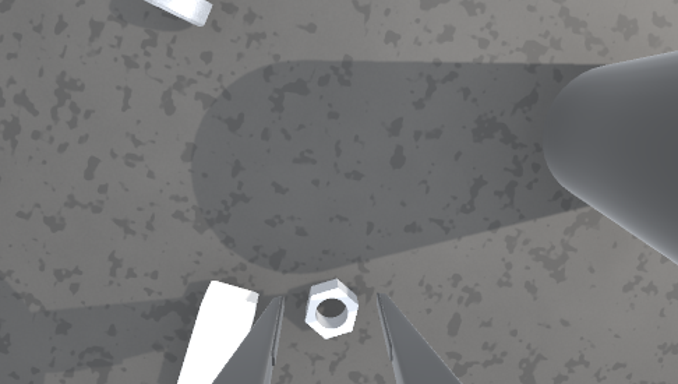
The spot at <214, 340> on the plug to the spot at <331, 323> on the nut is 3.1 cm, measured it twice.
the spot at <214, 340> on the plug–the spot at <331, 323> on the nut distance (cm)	3.1
